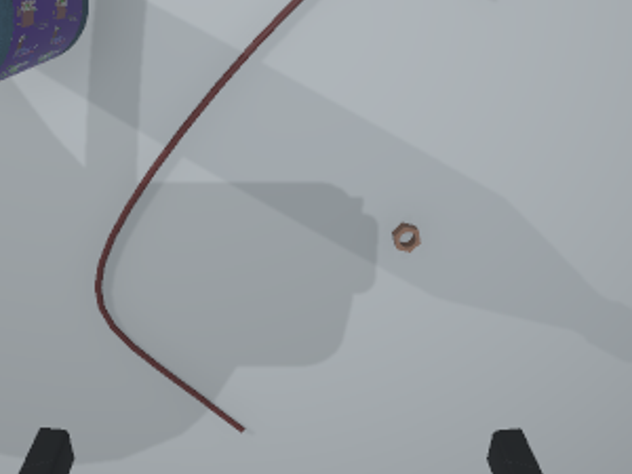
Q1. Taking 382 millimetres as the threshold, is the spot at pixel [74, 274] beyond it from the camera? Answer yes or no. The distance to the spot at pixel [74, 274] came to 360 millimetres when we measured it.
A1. No

